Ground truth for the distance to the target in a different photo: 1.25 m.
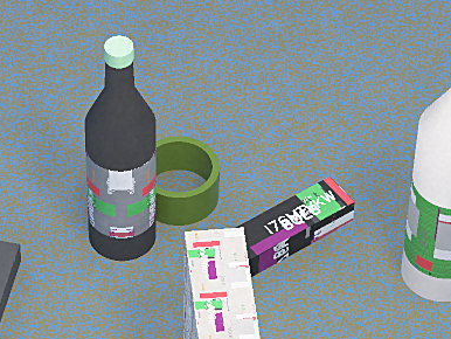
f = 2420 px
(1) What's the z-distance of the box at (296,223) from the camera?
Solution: 2.68 m
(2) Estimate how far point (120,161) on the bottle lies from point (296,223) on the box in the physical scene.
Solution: 0.23 m
